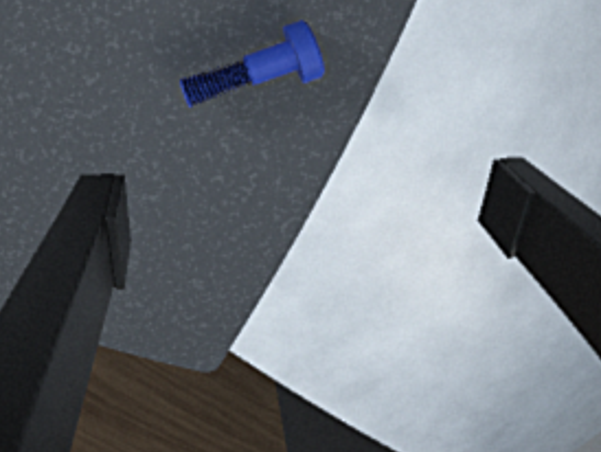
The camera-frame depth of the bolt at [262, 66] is 9.4 in.
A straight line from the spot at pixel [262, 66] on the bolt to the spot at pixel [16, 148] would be 5.8 in long.
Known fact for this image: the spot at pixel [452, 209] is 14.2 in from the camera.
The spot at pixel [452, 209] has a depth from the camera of 14.2 in.
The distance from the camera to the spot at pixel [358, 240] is 14 in.
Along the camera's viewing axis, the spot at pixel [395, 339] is 16.7 in out.
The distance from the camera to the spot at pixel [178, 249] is 13 in.
